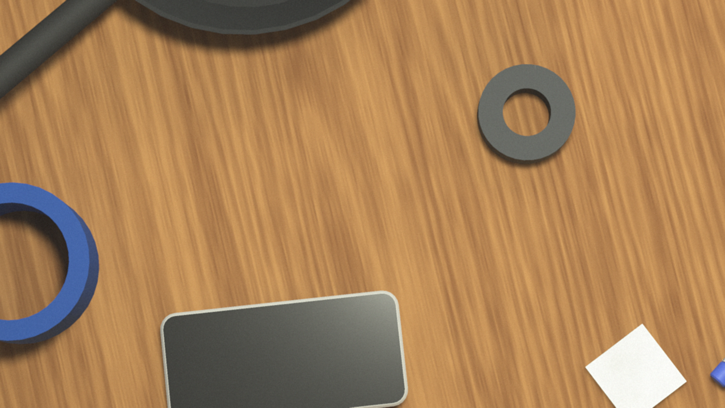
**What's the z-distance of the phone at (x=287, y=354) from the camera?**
1.37 meters.

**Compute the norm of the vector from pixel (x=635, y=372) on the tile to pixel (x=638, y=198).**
0.12 meters.

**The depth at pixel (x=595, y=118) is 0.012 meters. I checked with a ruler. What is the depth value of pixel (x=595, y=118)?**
Roughly 1.39 meters. The 0.012 meters figure must have the wrong number or unit.

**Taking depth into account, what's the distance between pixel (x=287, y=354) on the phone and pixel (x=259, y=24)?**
0.22 meters.

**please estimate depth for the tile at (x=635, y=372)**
1.37 meters.

